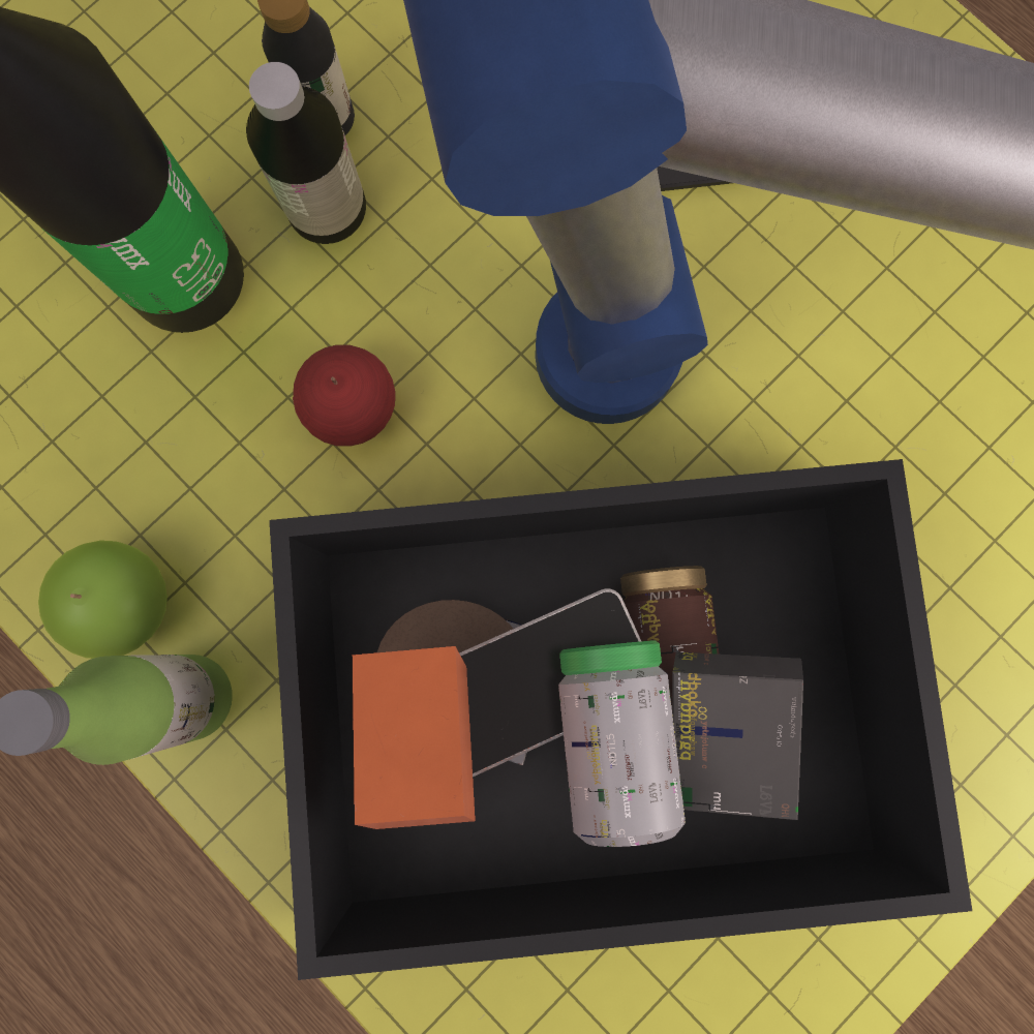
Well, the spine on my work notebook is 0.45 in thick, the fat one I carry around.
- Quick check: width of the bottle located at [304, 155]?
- 2.3 in
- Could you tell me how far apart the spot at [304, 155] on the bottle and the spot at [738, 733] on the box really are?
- 17.5 in
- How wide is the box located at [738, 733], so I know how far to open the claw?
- 2.8 in
